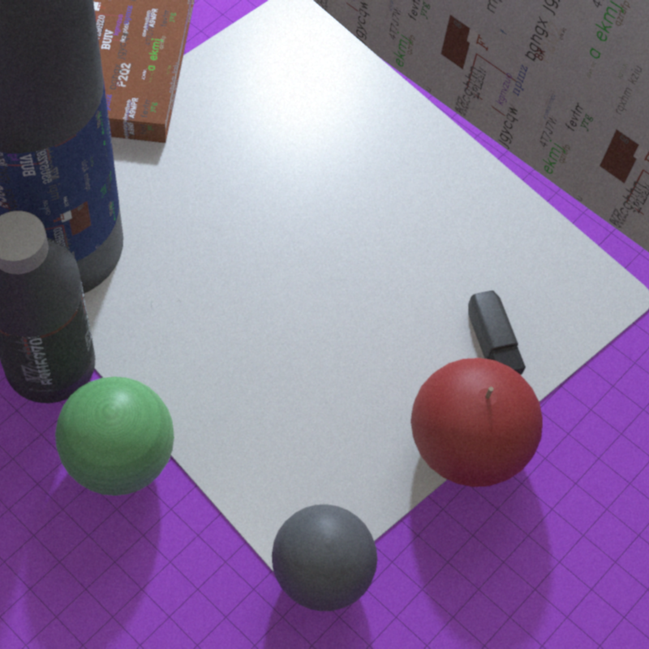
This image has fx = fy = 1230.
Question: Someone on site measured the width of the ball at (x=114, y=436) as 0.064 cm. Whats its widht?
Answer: Roughly 0.064 m. The 0.064 cm figure must have the wrong number or unit.

